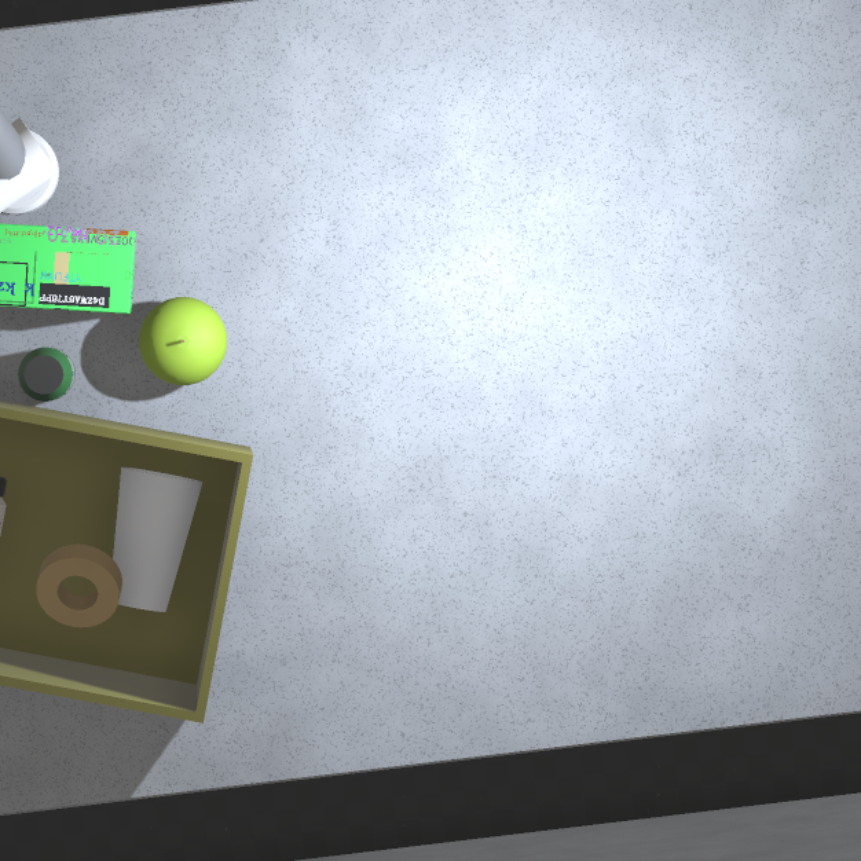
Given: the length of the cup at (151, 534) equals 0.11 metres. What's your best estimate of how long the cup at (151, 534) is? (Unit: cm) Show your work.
Physical span = 11.0 cm (given)
Answer: 11.0 cm
